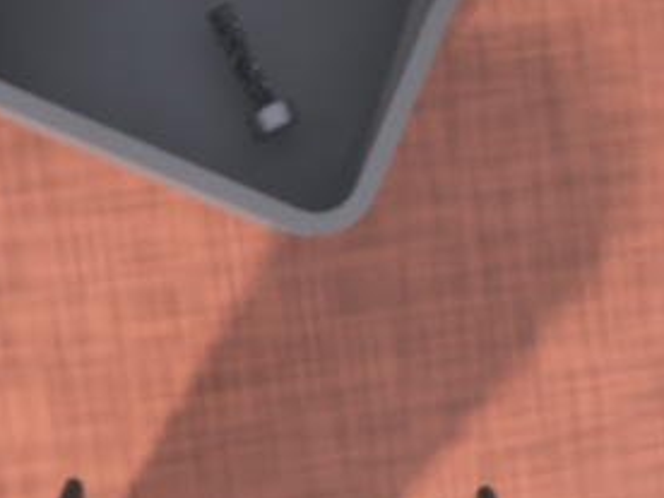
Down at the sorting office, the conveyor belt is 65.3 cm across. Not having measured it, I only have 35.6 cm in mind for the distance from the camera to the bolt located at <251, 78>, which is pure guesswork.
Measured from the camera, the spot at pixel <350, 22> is 22.3 cm away.
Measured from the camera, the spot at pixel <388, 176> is 22.8 cm away.
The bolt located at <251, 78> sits 20.7 cm from the camera.
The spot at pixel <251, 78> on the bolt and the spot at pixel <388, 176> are 5.2 cm apart.
